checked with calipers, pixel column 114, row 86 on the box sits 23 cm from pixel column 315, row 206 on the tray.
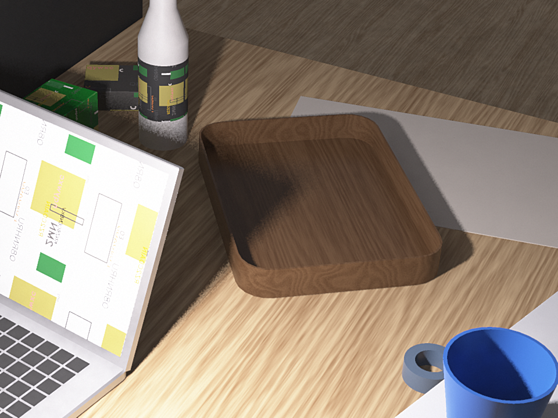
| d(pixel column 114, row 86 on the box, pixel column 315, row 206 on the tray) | 23 cm |
